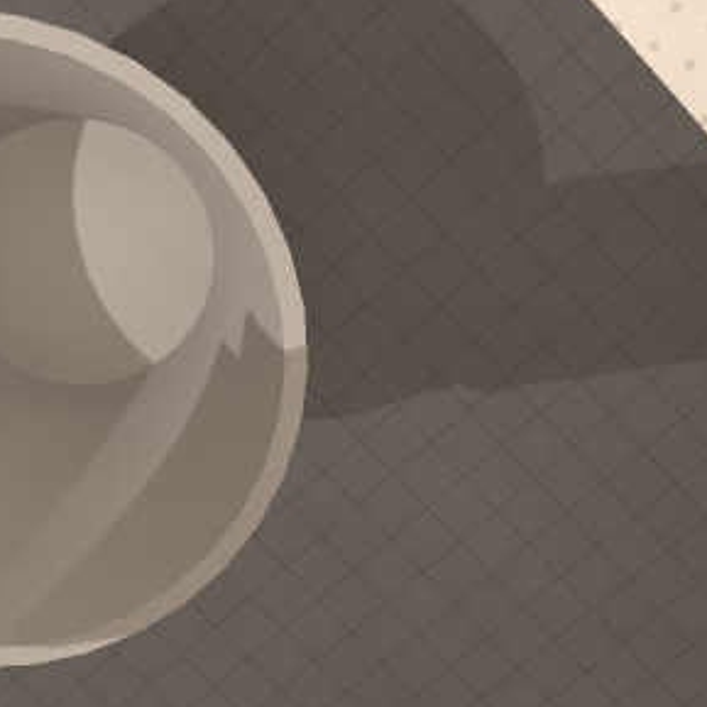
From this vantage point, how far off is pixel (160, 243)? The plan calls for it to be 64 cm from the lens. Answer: about 18.4 cm
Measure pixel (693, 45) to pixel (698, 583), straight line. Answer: about 12.1 cm
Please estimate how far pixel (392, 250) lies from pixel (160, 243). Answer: about 5 cm
